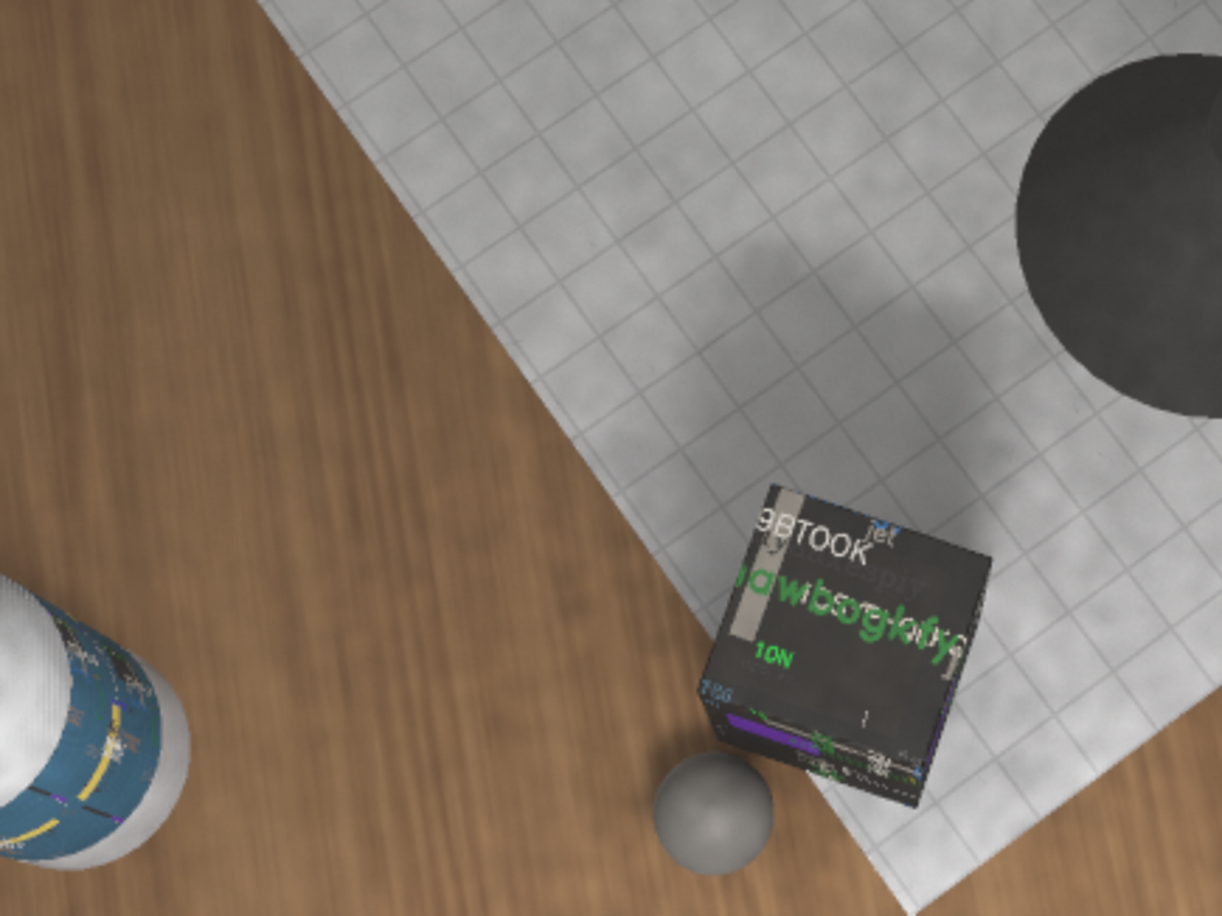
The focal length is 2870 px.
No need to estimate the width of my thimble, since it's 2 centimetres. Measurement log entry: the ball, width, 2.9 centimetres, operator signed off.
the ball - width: 2.9 centimetres.
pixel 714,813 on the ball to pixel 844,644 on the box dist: 8 centimetres.
